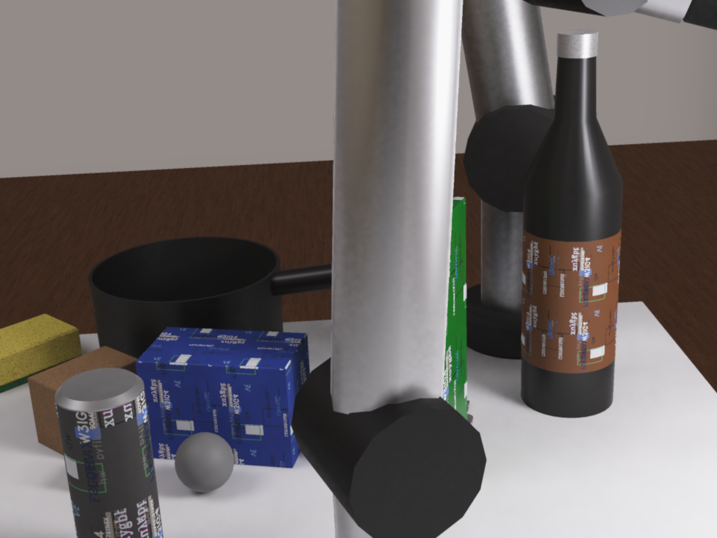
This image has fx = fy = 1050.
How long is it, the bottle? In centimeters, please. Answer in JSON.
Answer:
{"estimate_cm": 30.4}
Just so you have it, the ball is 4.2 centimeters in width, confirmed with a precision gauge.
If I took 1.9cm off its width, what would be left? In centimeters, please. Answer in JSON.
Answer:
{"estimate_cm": 2.3}
